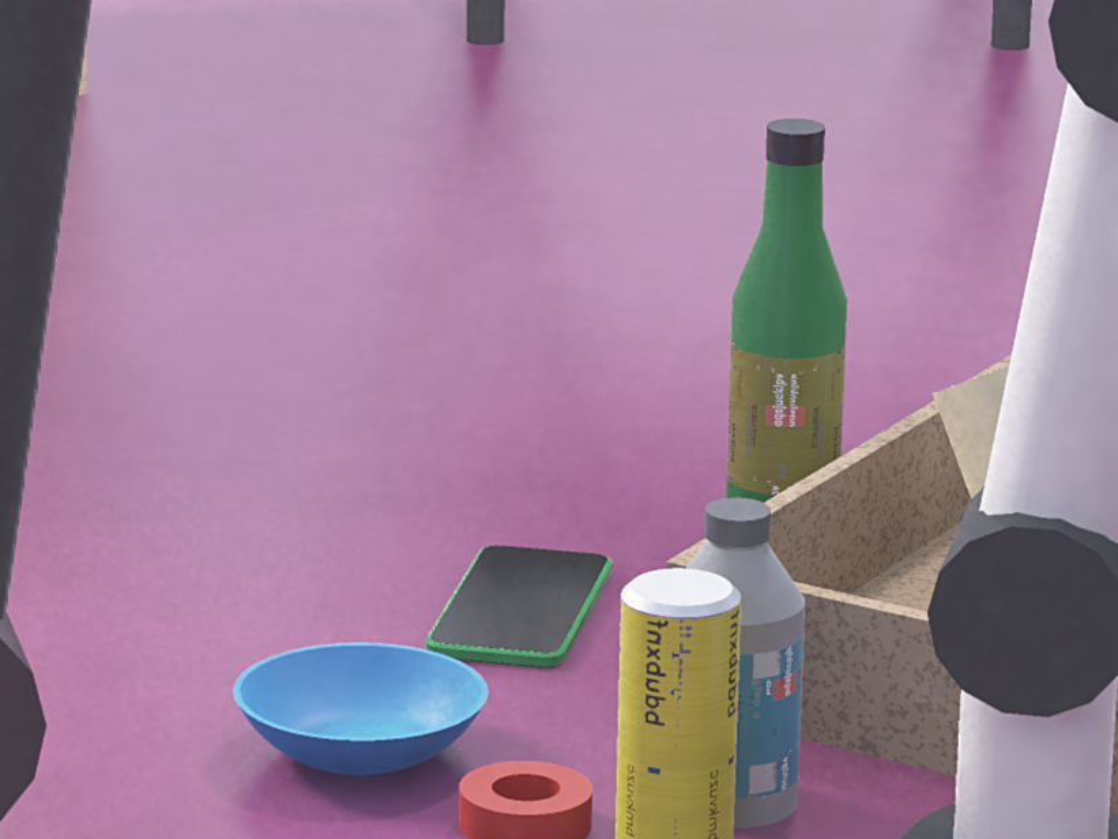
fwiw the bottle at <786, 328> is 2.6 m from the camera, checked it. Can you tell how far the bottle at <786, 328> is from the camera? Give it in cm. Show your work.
Depth = 260.0 cm (as stated)
Answer: 260.0 cm
